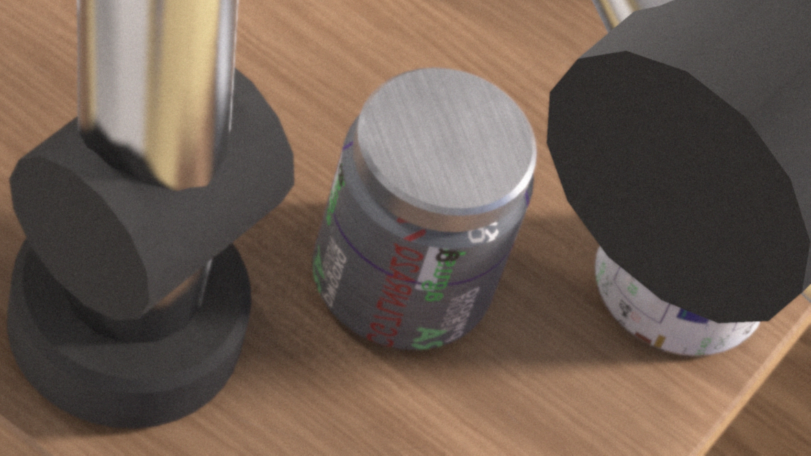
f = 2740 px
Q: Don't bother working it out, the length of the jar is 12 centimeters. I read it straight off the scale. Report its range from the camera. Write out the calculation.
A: Real size: about 12.0 cm (from the question)
Opposite edges: (375, 342), (471, 74)
Size in the image = sqrt((471 - 375)^2 + (342 - 74)^2) = 285 px
Distance = focal length * real size / size in the image = 2740 * 12.0 / 285 = 115.4 cm
